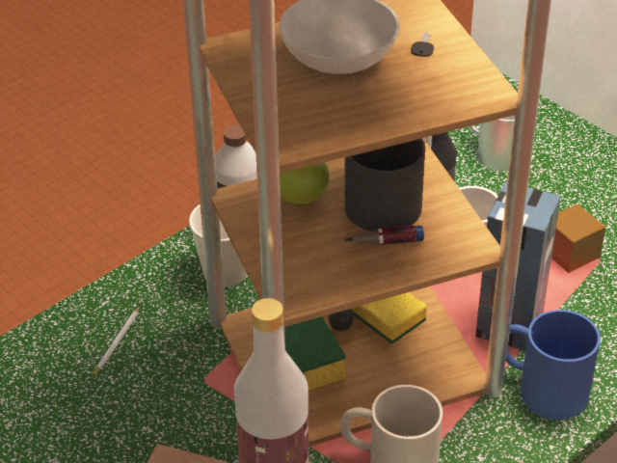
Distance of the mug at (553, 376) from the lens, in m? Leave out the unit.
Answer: 1.56
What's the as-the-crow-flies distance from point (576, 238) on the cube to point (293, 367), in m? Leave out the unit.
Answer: 0.54
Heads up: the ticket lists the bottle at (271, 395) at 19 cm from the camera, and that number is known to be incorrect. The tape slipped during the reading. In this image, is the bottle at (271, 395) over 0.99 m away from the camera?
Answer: yes
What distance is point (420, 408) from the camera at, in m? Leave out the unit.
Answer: 1.53
